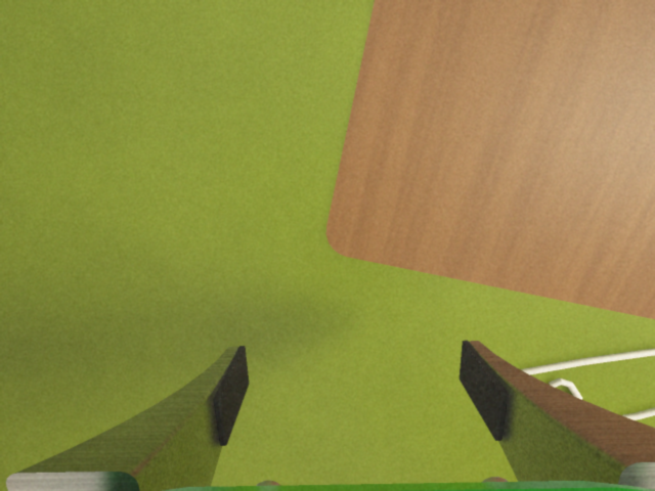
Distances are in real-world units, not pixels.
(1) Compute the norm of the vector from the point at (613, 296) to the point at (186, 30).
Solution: 21.1 cm
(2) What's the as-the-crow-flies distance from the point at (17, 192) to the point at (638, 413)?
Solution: 31.8 cm
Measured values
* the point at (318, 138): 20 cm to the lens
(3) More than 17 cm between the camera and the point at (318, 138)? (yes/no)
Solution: Yes
